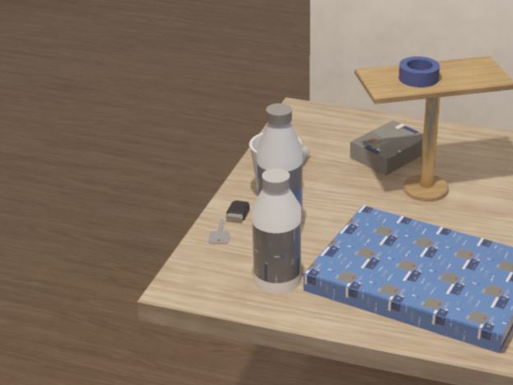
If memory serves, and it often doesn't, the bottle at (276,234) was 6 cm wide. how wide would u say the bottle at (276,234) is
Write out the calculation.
Distance from the camera ≈ 109.0 cm
Edges: (252, 231), (300, 231)
Size in pixels = 300 - 252 = 48 px
Focal length ≈ 990 px
True size = distance from the camera × size in pixels / focal length = 109.0 × 48 / 990 = 5.3 cm
